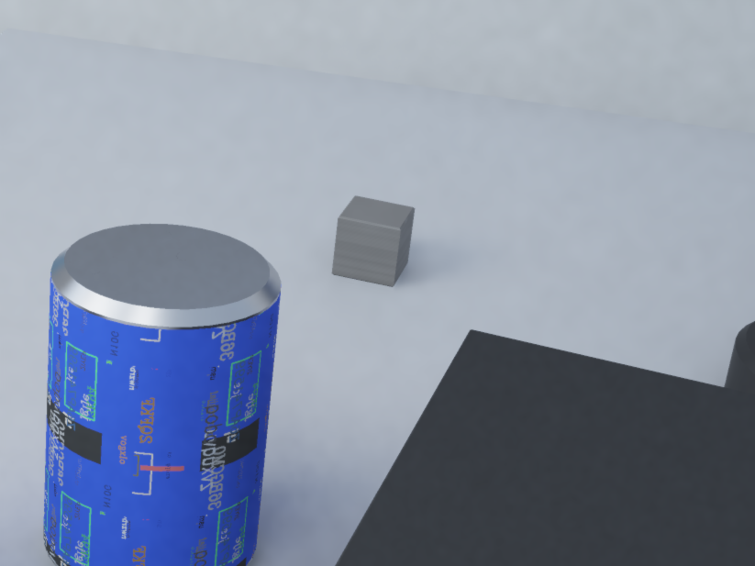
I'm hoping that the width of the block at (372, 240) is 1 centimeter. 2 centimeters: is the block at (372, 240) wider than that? Yes
